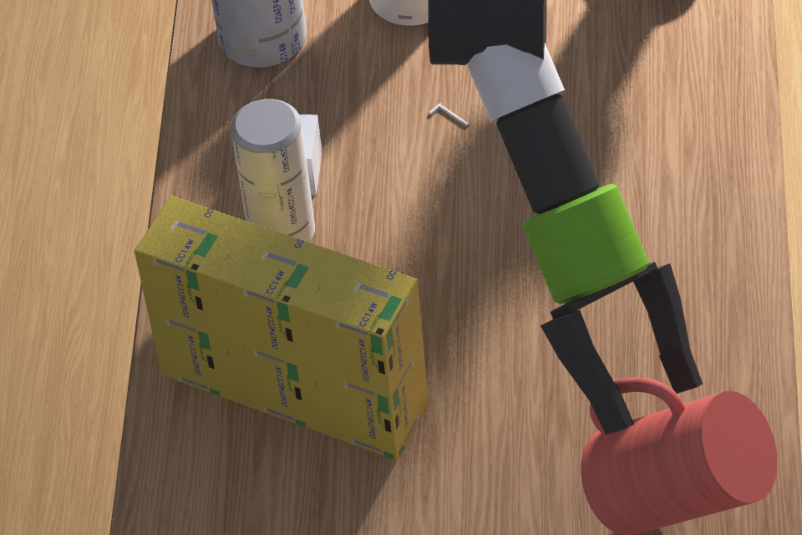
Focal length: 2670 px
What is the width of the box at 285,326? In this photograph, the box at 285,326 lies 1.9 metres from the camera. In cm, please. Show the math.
Distance = 190.0 cm, as given
Opposite edges: (139, 272), (425, 376)
Span in pixels = sqrt((425 - 139)**2 + (376 - 272)**2) = 304 px
Real span = distance * span in pixels / focal length = 190.0 * 304 / 2670 = 21.6 cm
